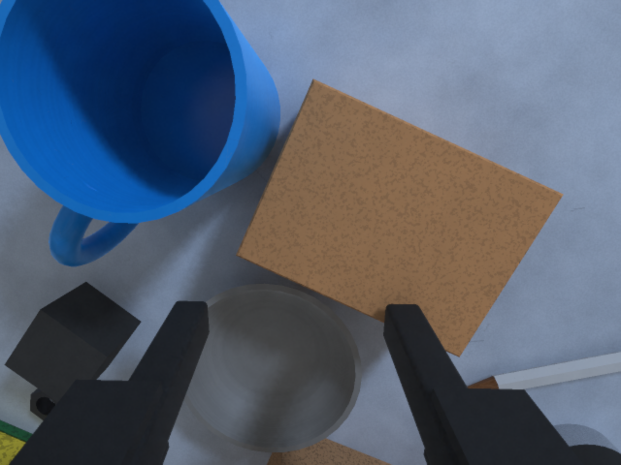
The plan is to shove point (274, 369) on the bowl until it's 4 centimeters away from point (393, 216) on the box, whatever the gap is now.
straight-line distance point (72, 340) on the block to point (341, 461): 15 centimeters.
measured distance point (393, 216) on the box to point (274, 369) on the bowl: 12 centimeters.
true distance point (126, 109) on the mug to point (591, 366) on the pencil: 26 centimeters.
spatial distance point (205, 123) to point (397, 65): 9 centimeters.
